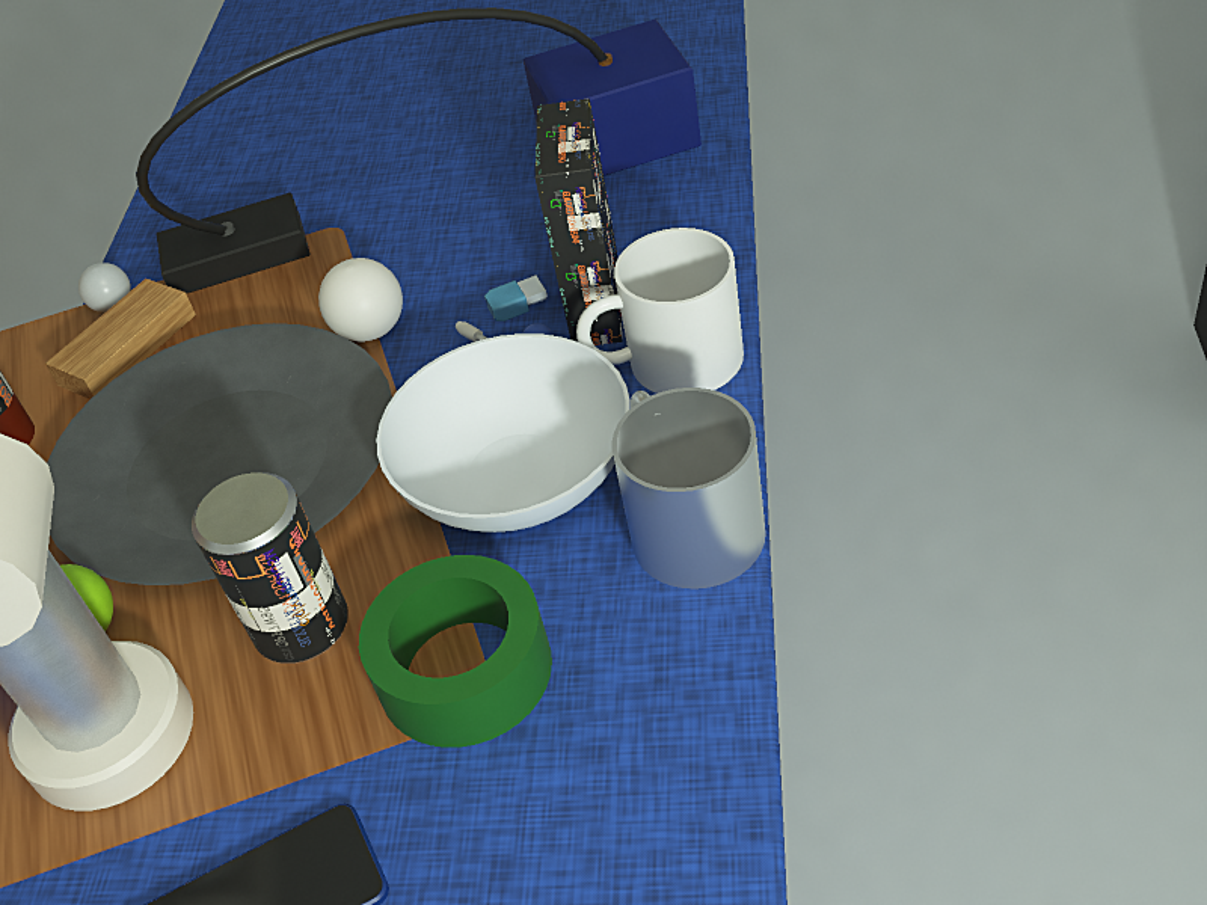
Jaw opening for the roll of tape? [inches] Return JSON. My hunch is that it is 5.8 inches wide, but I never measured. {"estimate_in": 4.3}
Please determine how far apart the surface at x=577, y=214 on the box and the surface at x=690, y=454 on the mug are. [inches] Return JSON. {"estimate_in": 7.7}
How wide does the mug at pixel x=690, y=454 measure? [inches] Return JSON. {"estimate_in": 3.4}
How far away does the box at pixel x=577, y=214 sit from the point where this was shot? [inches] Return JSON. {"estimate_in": 39.2}
